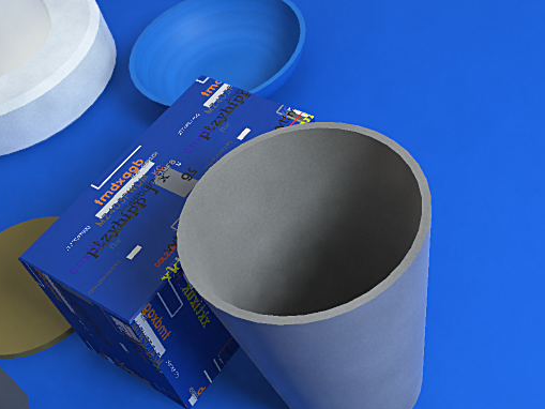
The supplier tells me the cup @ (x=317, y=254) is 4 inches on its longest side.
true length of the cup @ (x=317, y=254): 4 inches
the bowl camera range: 18 inches
